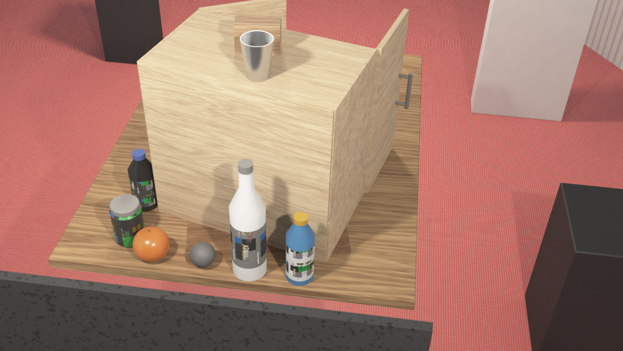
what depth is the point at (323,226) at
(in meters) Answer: 1.57 m
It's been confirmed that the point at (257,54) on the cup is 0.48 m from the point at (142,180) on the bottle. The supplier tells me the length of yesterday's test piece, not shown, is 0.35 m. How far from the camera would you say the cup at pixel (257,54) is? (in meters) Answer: 1.39 m
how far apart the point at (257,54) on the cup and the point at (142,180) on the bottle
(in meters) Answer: 0.48 m
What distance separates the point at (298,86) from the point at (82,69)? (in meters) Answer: 2.66 m
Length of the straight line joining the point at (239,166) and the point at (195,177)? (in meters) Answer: 0.25 m
